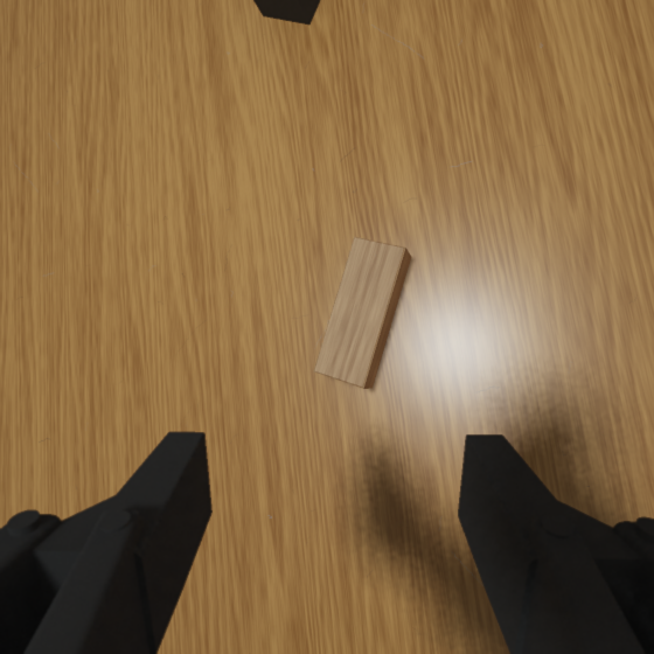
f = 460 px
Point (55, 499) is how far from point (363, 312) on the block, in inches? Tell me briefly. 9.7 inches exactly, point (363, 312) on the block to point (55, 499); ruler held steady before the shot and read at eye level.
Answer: Going straight from point (363, 312) on the block to point (55, 499) covers 9.7 inches.
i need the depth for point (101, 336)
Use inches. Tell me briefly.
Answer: Point (101, 336) has a depth from the camera of 12.1 inches.
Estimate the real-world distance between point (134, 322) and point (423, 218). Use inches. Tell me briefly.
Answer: A string stretched from point (134, 322) to point (423, 218) would measure 7.7 inches.
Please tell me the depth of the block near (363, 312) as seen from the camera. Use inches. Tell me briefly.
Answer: Along the camera's viewing axis, the block near (363, 312) is 9 inches out.
